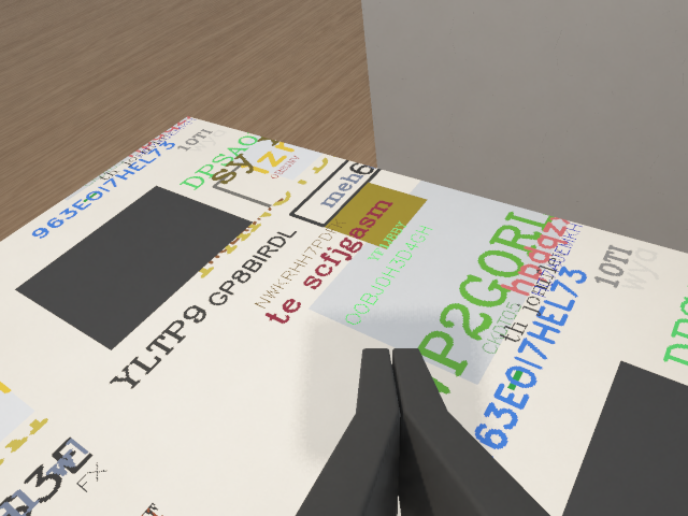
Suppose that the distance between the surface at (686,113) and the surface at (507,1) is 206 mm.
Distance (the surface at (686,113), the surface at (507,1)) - 206 mm
